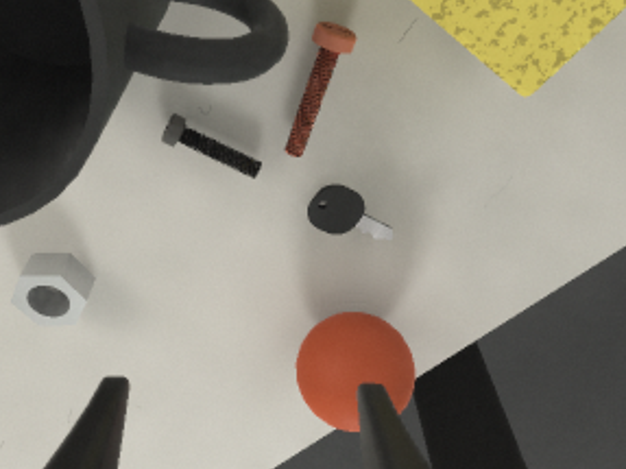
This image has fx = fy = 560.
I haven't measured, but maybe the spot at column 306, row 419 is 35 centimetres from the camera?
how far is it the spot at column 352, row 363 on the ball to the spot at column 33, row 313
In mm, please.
152
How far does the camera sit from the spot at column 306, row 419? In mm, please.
344
